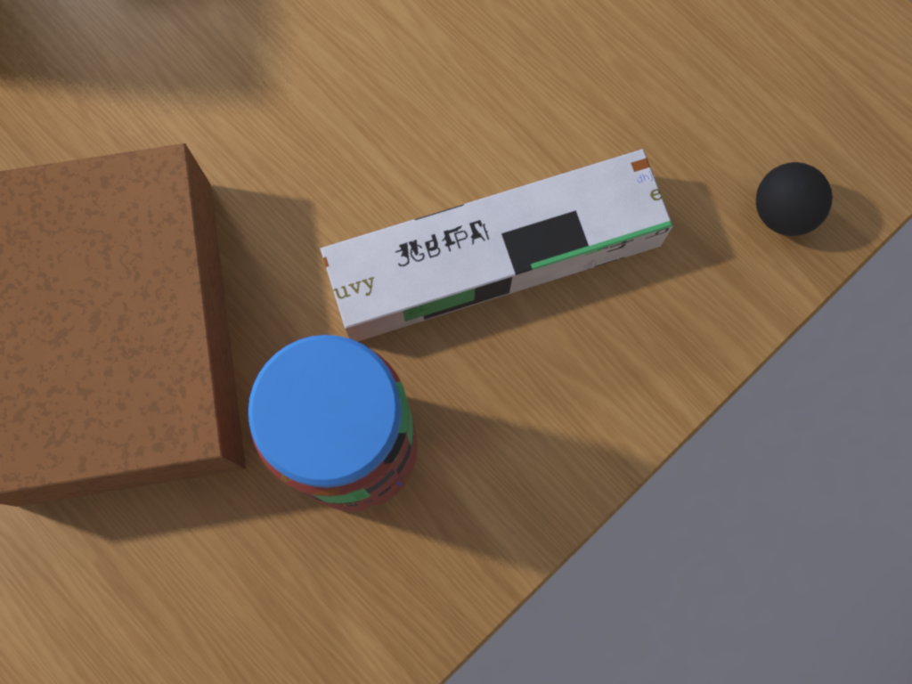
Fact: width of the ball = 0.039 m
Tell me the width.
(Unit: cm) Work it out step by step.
Physical size: about 3.9 cm (given)
So the width is 3.9 cm.
